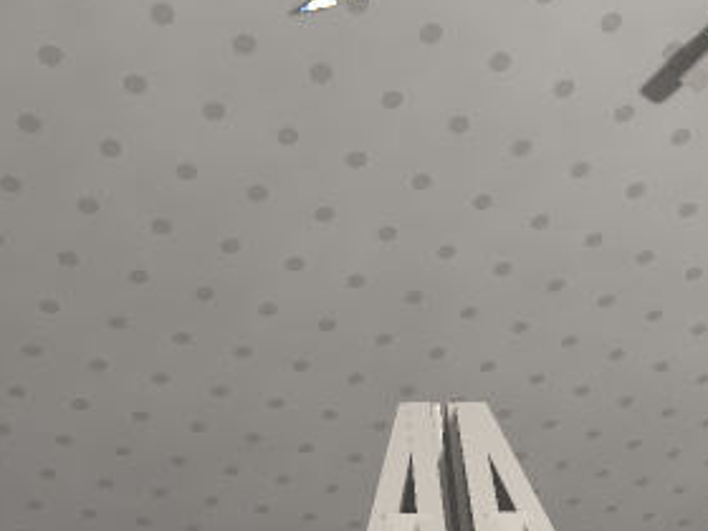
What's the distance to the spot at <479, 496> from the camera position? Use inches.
3.4
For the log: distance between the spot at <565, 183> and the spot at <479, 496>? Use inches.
14.1
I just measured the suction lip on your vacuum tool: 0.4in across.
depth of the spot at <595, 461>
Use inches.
23.1
